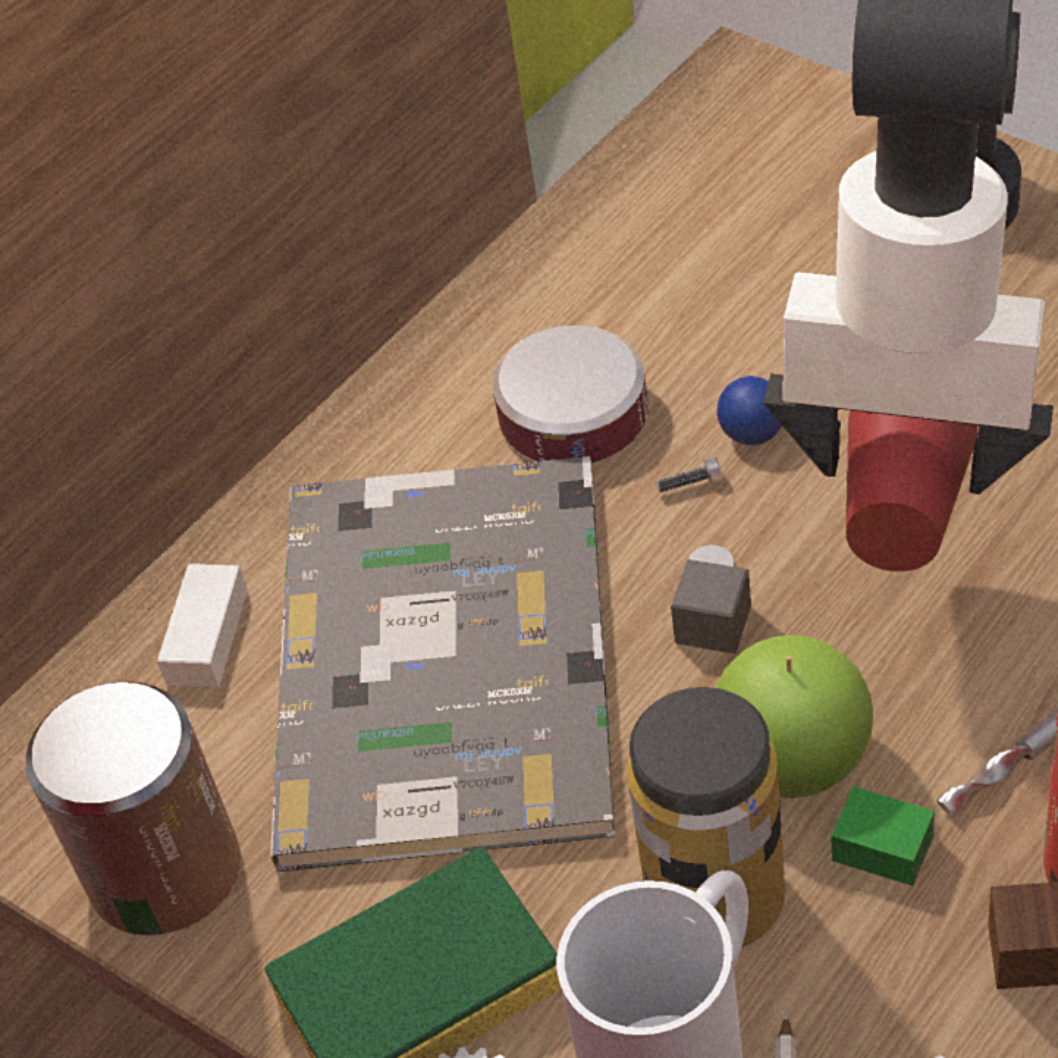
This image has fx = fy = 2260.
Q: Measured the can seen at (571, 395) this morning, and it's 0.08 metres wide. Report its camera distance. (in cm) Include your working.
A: Real span ≈ 8.0 cm (your figure)
Opposite edges: (493, 394), (646, 394)
Span in the image = 646 - 493 = 153 px
Distance = focal length * real span / span in the image = 2260 * 8.0 / 153 = 118.2 cm
